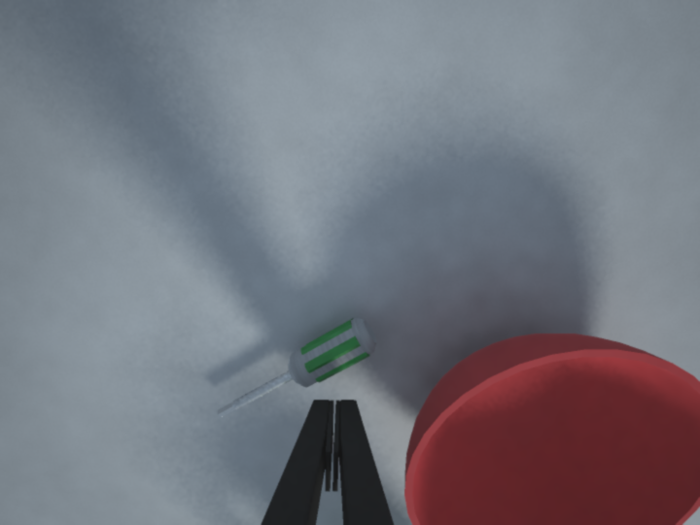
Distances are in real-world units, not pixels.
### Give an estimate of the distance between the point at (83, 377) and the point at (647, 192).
27.9 cm

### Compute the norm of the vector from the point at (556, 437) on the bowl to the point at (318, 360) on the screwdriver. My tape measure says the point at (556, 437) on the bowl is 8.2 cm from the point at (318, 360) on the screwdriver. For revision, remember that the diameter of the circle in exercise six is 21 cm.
8.2 cm

